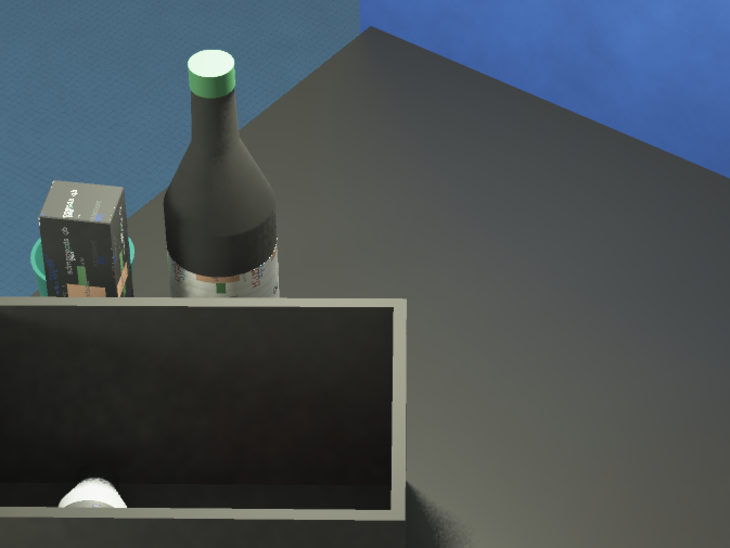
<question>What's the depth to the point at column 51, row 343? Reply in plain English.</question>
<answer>About 1.7 meters.</answer>
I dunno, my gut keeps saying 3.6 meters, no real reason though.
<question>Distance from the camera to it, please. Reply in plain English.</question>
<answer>Around 1.7 meters.</answer>
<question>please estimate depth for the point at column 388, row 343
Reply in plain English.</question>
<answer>Approximately 1.69 meters.</answer>
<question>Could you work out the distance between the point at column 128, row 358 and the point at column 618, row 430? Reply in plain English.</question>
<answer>Looks like 0.36 meters.</answer>
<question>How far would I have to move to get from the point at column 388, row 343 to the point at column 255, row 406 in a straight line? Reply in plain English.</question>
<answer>Roughly 0.11 meters in a straight line.</answer>
